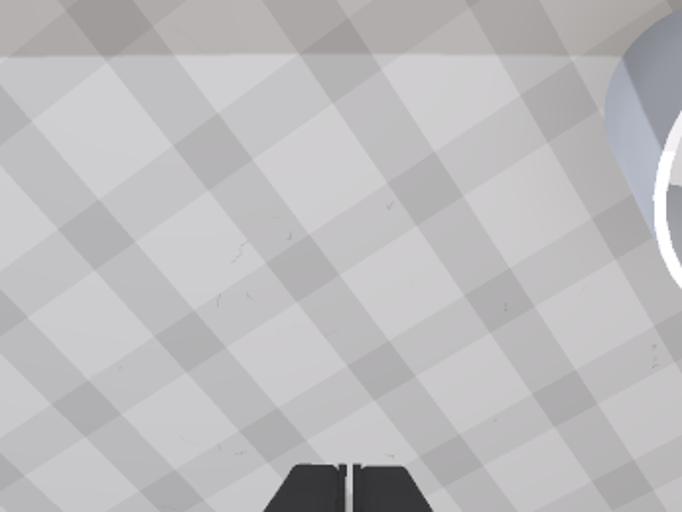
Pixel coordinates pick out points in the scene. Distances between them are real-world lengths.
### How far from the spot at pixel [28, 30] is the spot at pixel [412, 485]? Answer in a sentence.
Measured in 3D, the distance from the spot at pixel [412, 485] to the spot at pixel [28, 30] is 21.9 cm.

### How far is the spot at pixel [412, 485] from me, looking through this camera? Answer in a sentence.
In camera coordinates, the spot at pixel [412, 485] has a depth of 10.5 cm.

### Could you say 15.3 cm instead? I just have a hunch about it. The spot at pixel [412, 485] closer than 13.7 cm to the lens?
yes

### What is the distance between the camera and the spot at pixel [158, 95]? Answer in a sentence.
Relative to the camera, the spot at pixel [158, 95] sits at a depth of 27.6 cm.

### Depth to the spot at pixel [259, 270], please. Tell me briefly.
The depth of the spot at pixel [259, 270] is 30 cm.

